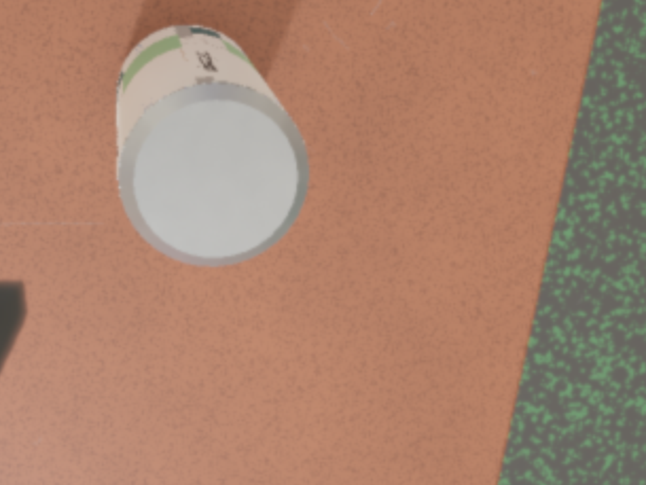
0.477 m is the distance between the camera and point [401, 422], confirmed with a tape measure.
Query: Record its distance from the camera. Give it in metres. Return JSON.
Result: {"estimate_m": 0.477}
